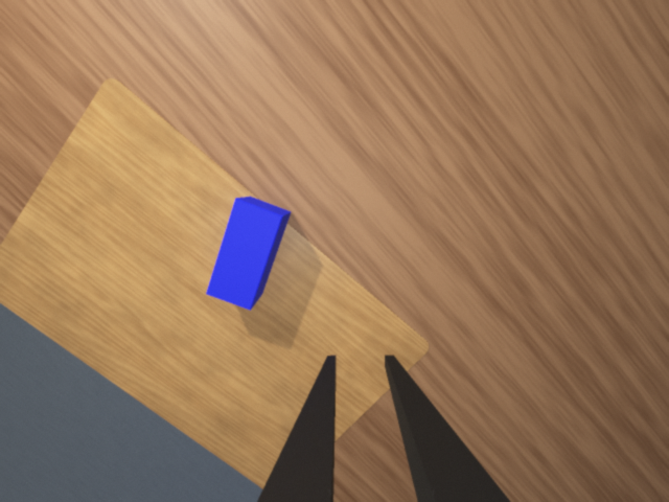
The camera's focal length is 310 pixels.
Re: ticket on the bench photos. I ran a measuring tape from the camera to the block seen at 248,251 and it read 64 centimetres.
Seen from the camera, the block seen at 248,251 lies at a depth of 64 centimetres.
